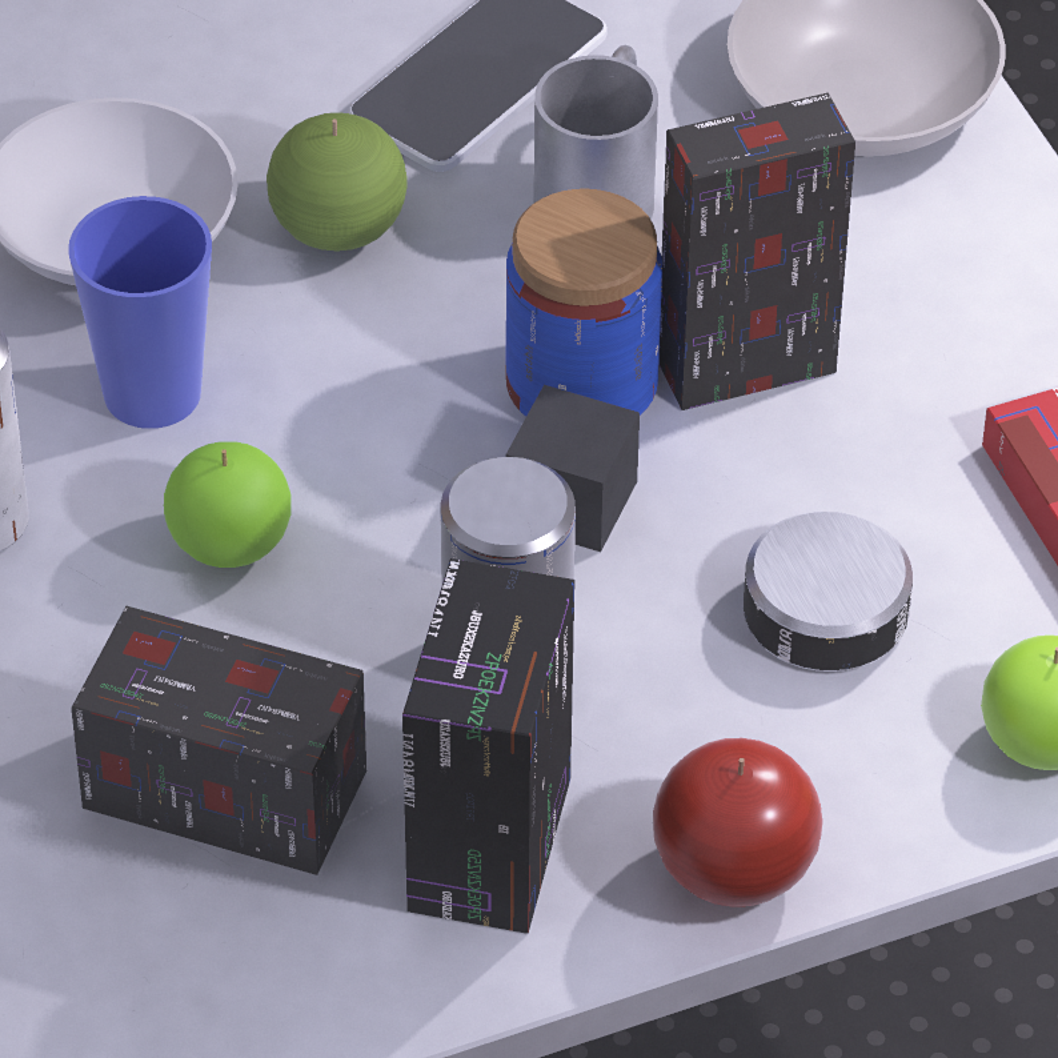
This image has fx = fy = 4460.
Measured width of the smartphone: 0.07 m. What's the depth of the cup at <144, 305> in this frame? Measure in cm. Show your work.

Physical span ≈ 12.4 cm
Opposite edges: (139, 196), (139, 427)
Apparent span = 427 − 196 = 231 px
Depth = focal length × physical span / apparent span = 4460 × 12.4 / 231 = 239.4 cm
